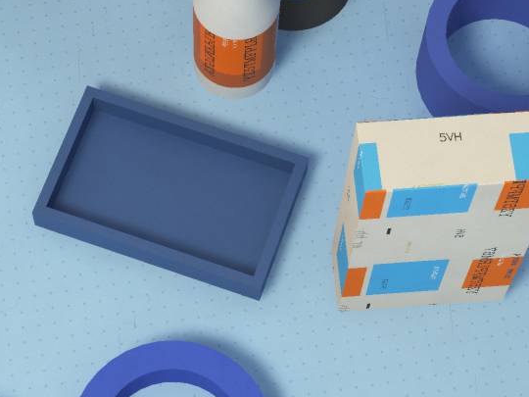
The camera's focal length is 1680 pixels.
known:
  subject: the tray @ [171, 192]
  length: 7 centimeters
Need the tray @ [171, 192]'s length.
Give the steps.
Real size = 7.0 cm (given)
So the length is 7.0 cm.
